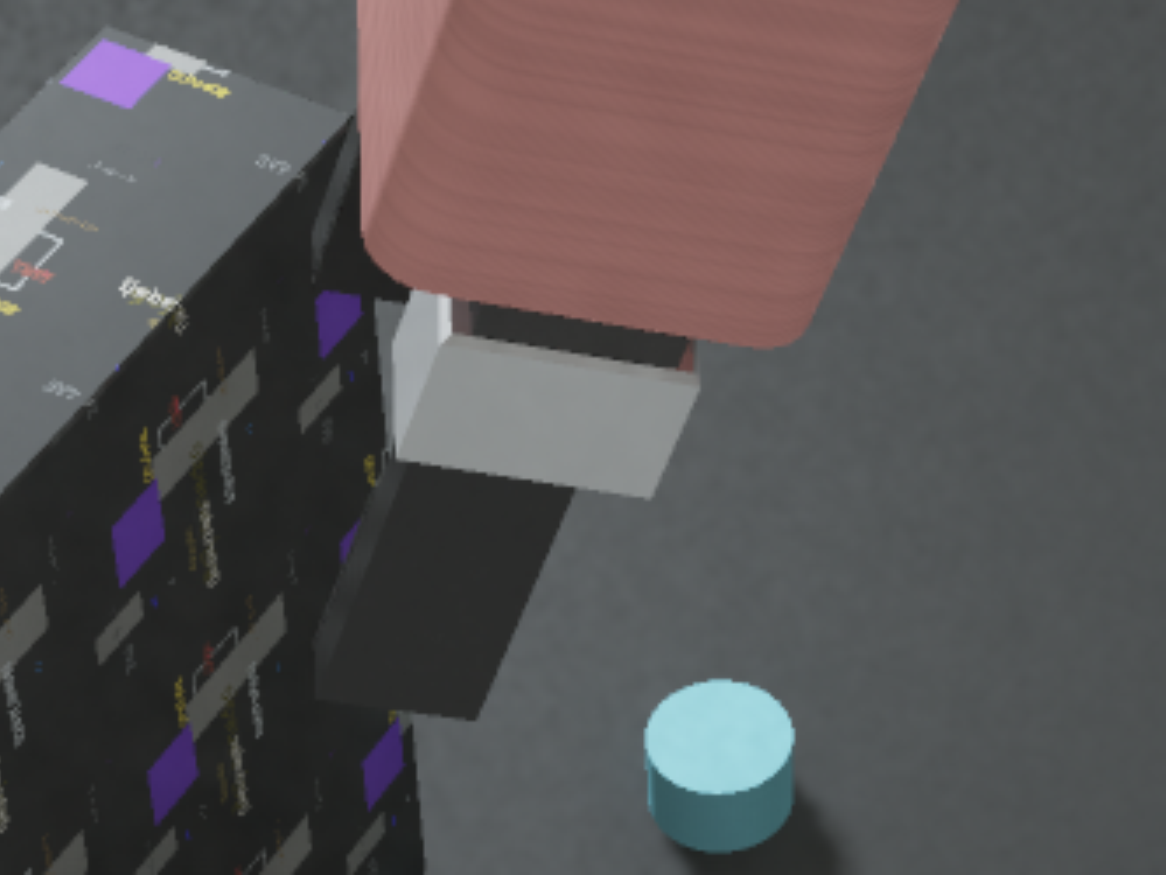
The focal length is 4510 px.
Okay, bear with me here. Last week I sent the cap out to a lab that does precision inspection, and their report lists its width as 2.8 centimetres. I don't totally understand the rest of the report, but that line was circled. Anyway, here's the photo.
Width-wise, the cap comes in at 2.8 centimetres.
